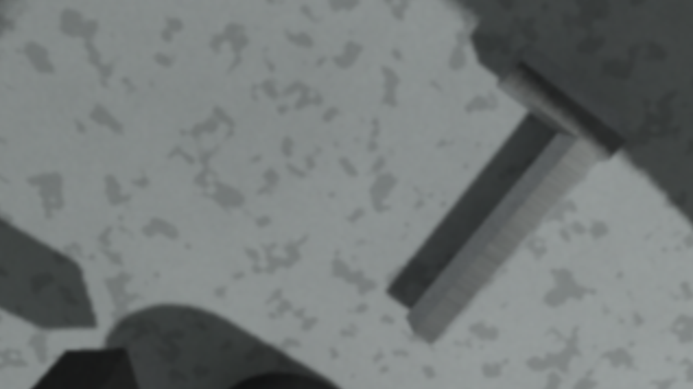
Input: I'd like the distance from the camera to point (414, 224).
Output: Roughly 12.1 cm from the viewpoint.
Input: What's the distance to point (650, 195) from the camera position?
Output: The depth is 11.4 cm.
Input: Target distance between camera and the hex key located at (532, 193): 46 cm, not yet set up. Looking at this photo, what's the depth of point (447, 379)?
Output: About 13.2 cm.
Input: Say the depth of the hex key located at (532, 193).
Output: It's 11 cm away.
